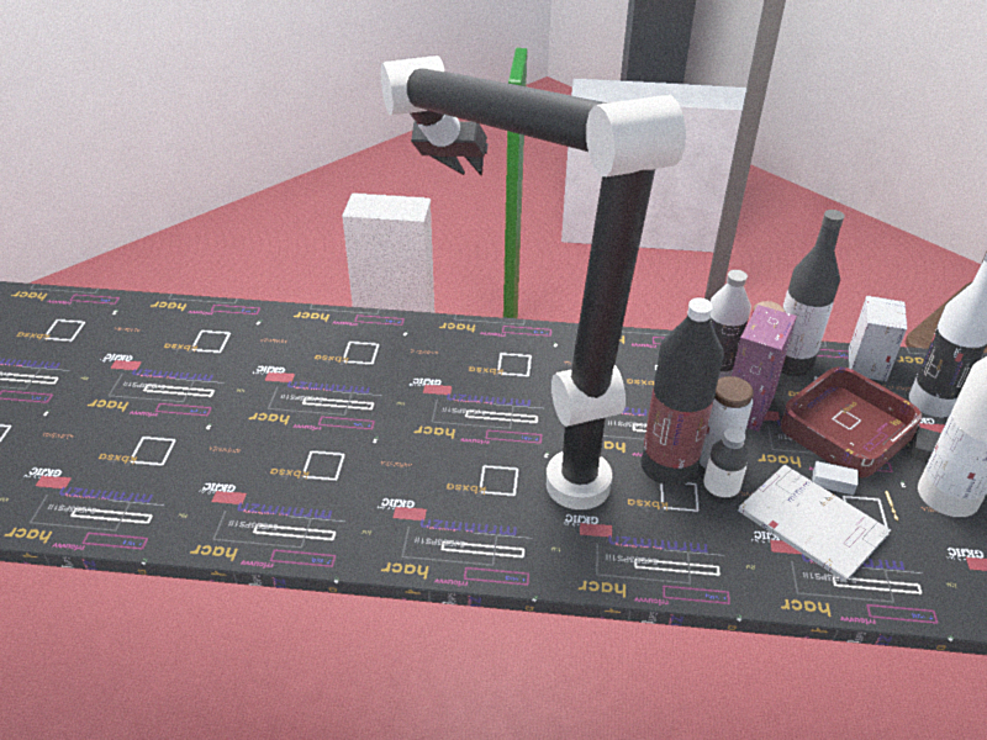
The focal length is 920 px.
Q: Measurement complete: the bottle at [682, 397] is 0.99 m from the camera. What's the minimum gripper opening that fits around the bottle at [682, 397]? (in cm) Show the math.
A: Depth = 99.0 cm, as given
Edge pixels: (654, 386), (714, 398)
Size in pixels = √((714 − 654)² + (398 − 386)²) = 61 px
Real size = depth × size in pixels ÷ focal length = 99.0 × 61 ÷ 920 = 6.6 cm
